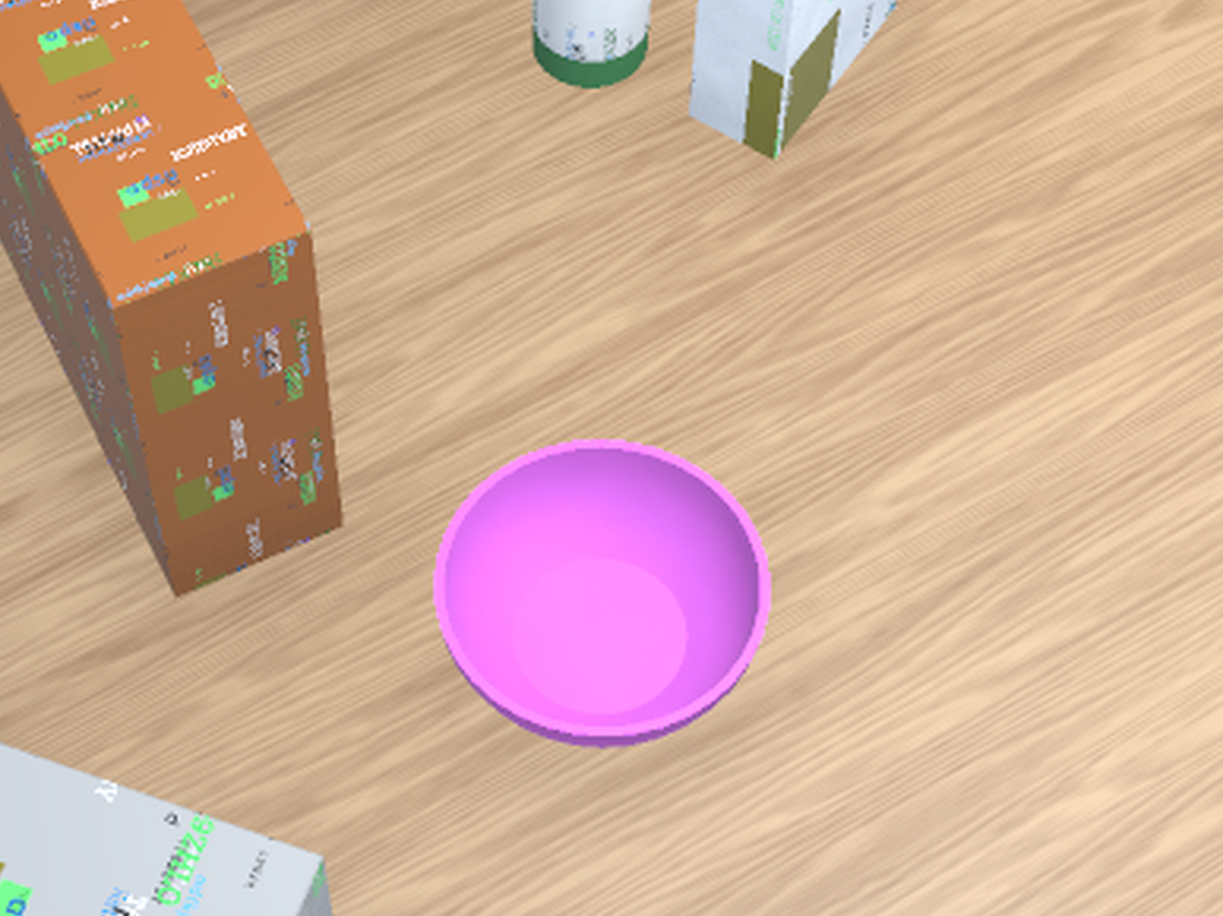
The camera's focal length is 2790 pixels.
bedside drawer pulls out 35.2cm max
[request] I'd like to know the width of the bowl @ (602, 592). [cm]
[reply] 10
